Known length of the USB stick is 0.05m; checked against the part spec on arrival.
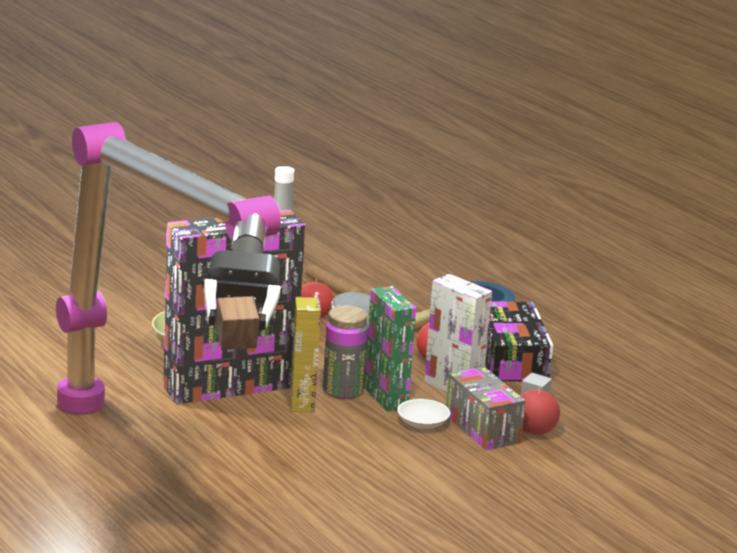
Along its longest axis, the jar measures 0.15m.
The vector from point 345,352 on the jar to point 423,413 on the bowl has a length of 0.15m.
